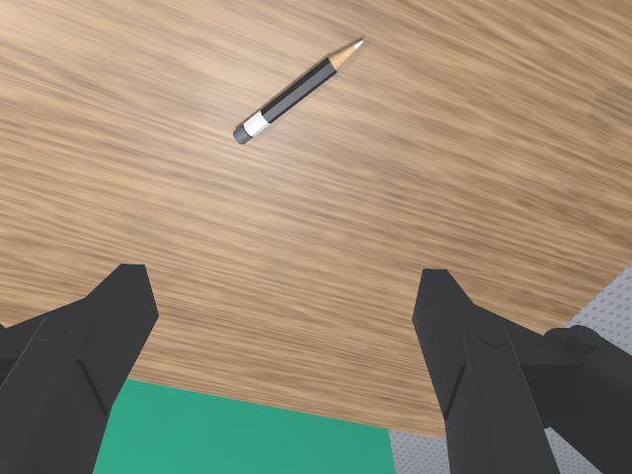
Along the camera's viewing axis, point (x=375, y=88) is 9.6 inches out.
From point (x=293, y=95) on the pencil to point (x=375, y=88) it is 2.2 inches.
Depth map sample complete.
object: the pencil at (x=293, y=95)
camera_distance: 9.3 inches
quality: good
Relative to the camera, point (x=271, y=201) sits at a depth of 11.5 inches.
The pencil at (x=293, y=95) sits 9.3 inches from the camera.
